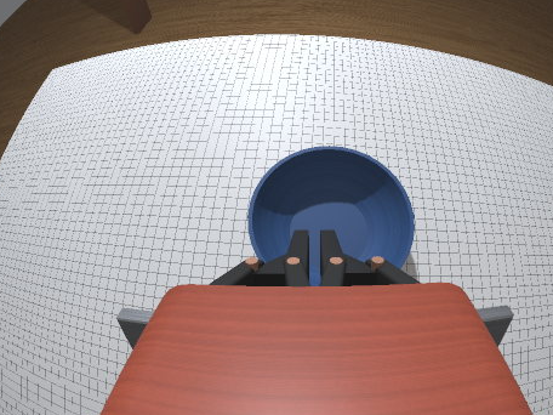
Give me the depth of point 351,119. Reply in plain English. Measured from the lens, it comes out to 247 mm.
247 mm.
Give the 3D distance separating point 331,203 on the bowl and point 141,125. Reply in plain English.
It comes to 195 mm.
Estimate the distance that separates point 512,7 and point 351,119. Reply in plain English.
Straight line: 2521 mm.
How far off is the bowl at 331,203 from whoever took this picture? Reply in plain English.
The camera is 211 mm from the bowl at 331,203.
